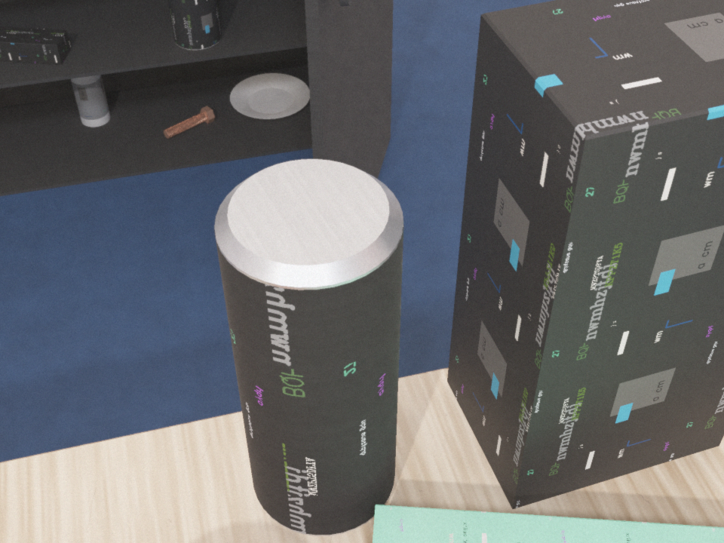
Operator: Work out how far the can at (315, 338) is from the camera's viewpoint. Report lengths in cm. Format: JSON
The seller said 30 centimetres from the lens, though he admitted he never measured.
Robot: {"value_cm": 26}
